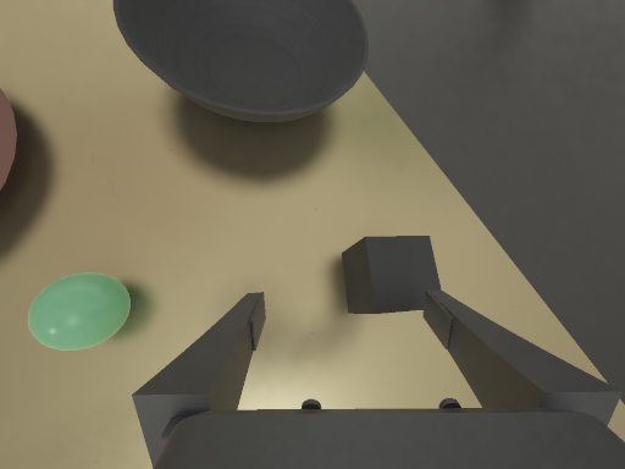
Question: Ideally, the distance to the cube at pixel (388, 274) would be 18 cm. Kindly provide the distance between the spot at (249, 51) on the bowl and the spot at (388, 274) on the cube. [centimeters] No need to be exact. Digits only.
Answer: 24

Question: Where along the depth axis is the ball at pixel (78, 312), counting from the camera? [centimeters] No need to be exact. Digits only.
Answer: 12

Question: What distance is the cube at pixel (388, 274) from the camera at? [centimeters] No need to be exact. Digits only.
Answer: 15

